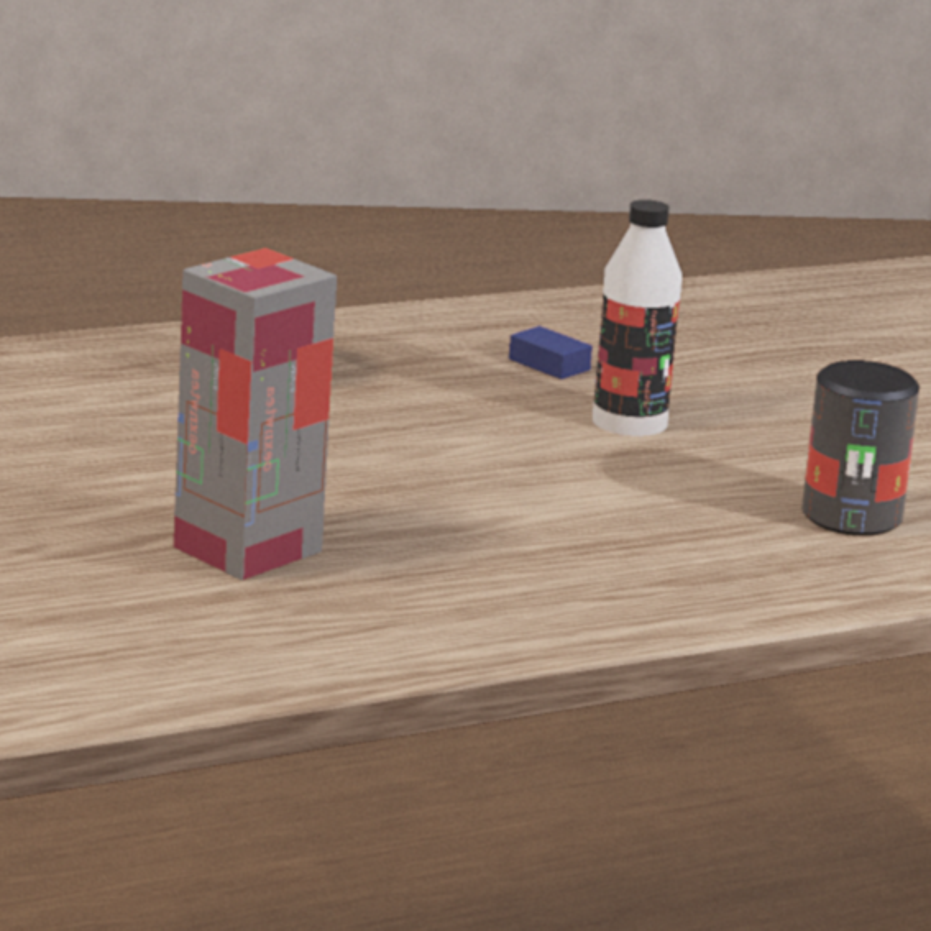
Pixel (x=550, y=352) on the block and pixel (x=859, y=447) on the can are 36 cm apart.
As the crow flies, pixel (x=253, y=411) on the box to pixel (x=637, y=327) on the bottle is 41 cm.
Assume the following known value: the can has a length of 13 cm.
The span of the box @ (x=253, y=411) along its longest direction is 23 cm.
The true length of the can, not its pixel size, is 13 cm.
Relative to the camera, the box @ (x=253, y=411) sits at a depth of 199 cm.
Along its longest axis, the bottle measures 19 cm.
